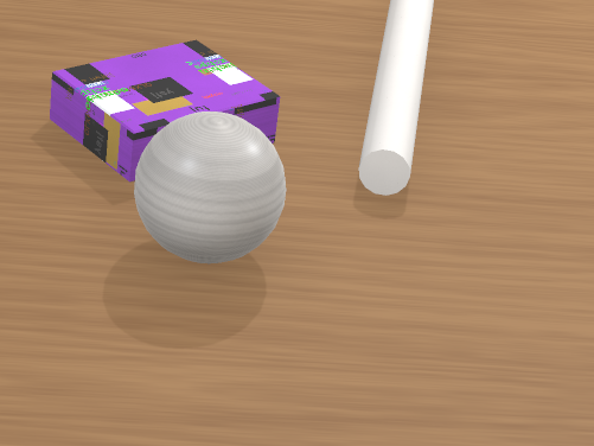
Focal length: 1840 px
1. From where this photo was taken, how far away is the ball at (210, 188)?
Roughly 77.6 cm.
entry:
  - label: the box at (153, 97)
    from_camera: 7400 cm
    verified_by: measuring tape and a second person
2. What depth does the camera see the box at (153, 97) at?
I think there's been a mix-up: it looks like 89.1 cm, not 7400 cm.
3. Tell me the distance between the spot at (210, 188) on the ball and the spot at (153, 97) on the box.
The distance is about 12.8 cm.
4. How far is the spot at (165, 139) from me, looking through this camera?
Around 79 cm.
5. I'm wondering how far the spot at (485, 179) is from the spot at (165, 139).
I get 19.7 cm.
